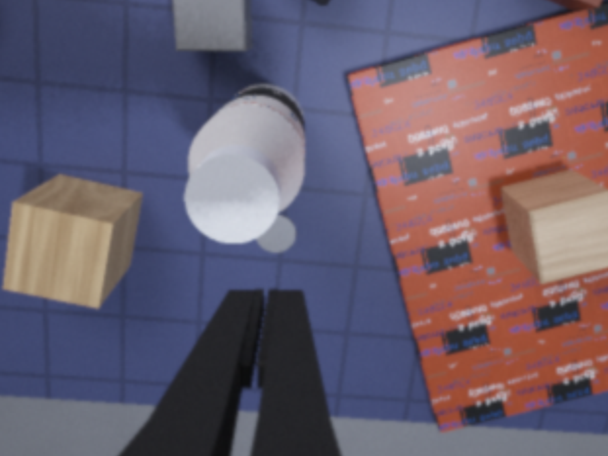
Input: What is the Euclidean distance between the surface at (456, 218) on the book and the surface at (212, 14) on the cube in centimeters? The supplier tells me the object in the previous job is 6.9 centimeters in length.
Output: 17.4 centimeters
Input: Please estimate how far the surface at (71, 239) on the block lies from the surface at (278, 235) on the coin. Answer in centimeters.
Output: 11 centimeters
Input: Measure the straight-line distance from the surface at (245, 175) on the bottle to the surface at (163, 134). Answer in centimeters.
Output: 14.3 centimeters
